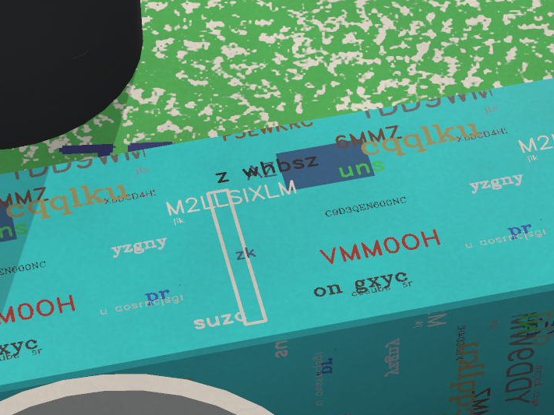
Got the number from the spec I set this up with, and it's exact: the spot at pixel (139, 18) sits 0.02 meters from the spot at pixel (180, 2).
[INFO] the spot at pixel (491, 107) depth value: 0.54 meters
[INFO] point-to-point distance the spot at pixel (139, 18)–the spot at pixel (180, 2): 0.02 meters
